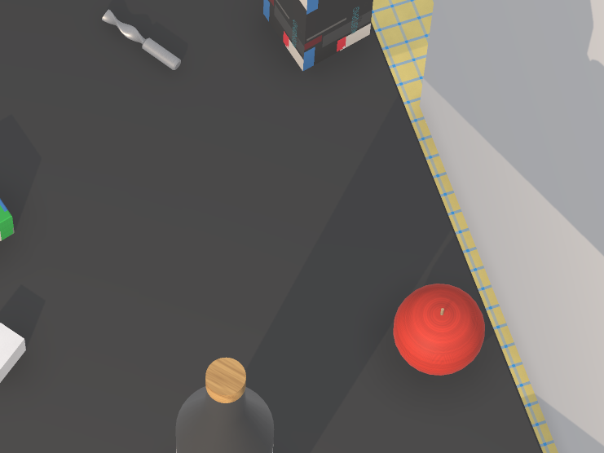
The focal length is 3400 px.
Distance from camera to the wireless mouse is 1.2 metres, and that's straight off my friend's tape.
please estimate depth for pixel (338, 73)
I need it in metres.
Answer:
2.95 metres
